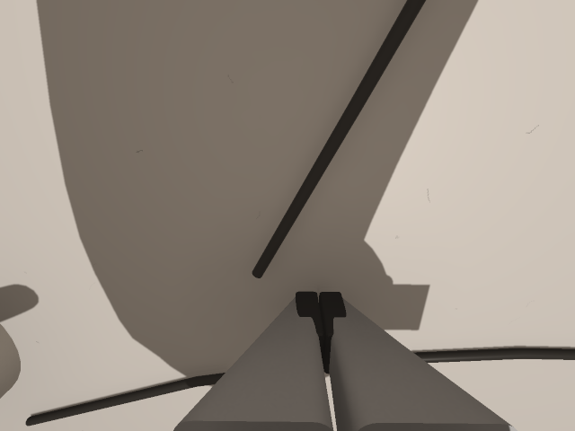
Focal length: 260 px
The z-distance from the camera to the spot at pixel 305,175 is 7.8cm.
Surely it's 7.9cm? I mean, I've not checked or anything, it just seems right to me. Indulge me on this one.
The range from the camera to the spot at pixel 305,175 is 7.8cm.
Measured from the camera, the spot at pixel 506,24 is 6.3cm away.
